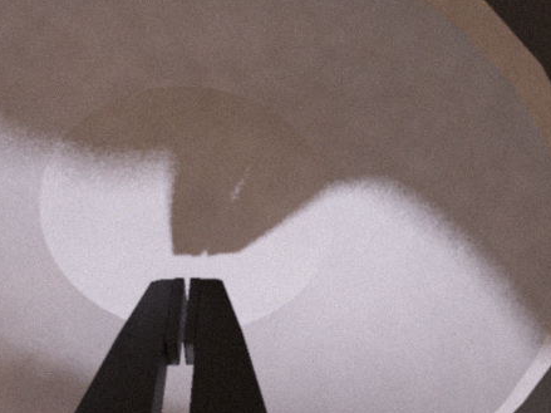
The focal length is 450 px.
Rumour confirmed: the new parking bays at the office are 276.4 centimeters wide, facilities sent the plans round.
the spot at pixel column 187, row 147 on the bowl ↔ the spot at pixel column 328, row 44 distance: 3.3 centimeters
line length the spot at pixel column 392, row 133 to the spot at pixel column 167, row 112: 3.9 centimeters
